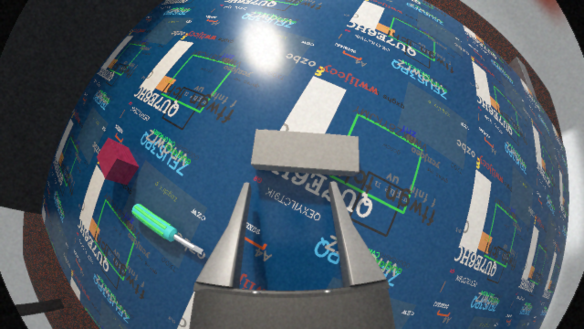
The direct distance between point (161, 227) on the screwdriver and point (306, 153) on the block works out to 15.7 cm.
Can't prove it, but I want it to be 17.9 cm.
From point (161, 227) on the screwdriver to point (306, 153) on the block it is 15.7 cm.
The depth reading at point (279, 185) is 17.5 cm.
